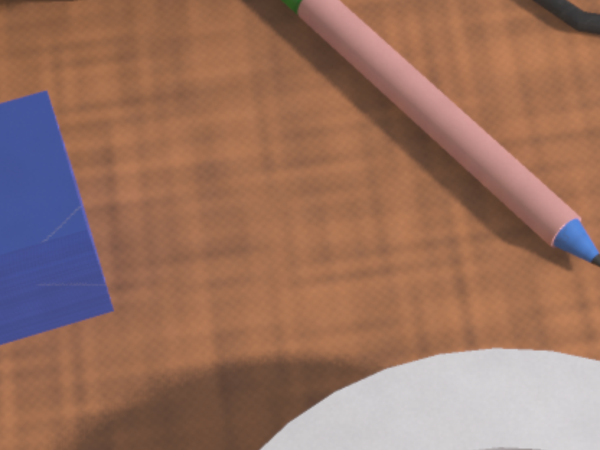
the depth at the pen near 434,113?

Approximately 392 millimetres

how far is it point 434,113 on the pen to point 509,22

Approximately 33 millimetres

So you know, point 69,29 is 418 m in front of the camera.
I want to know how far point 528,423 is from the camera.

Approximately 340 millimetres

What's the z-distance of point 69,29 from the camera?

That 418 m doesn't fit this picture. I'd estimate 418 millimetres.

